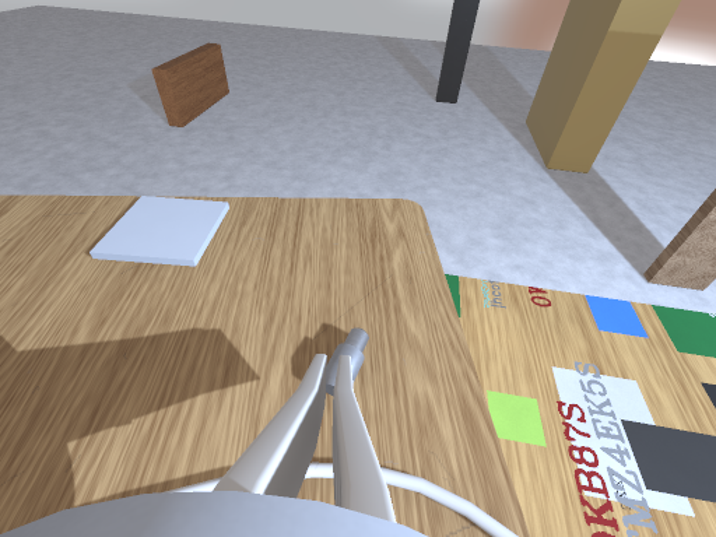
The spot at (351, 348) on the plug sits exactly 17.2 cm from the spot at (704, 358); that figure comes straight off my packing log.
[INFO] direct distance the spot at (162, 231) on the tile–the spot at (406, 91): 225.1 cm.
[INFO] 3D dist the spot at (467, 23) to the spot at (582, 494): 215.9 cm.
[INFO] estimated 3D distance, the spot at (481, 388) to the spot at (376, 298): 6.7 cm.
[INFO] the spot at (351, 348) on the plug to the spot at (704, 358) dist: 17.2 cm.
